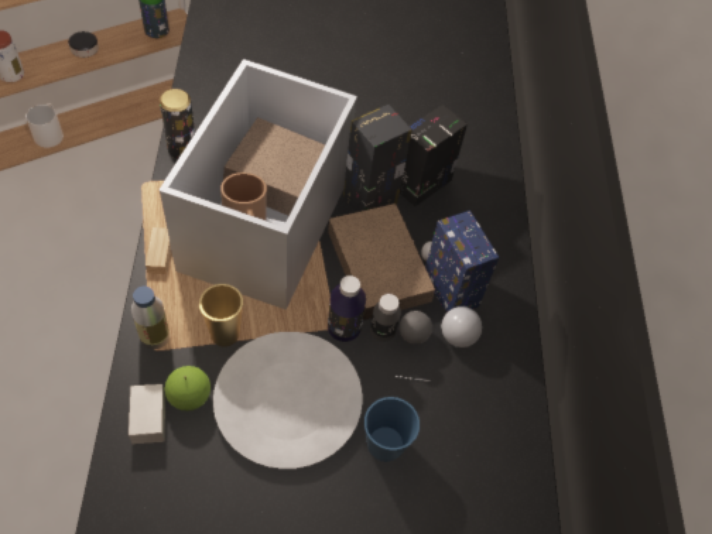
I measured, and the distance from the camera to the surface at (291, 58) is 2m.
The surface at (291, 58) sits 2m from the camera.
